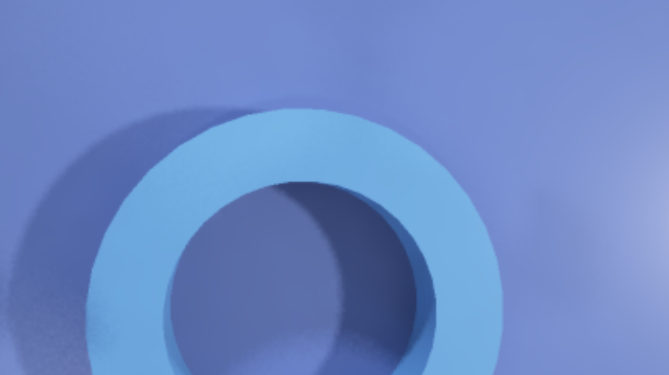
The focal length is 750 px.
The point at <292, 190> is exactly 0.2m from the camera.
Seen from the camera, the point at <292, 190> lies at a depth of 0.2m.
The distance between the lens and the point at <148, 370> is 0.175m.
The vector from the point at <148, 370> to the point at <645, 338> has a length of 0.138m.
